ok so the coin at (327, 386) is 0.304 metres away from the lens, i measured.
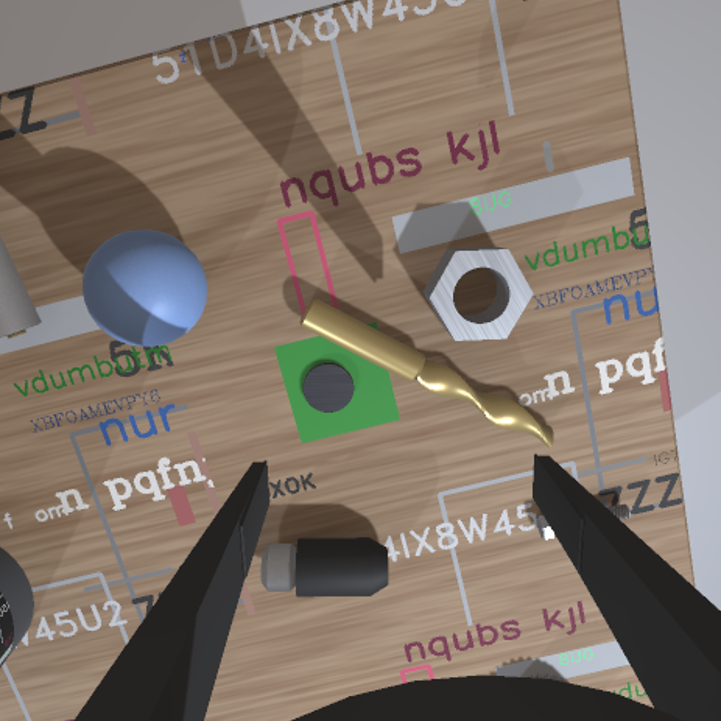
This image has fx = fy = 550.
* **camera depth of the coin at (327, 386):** 0.304 metres.
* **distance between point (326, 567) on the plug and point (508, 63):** 0.277 metres.
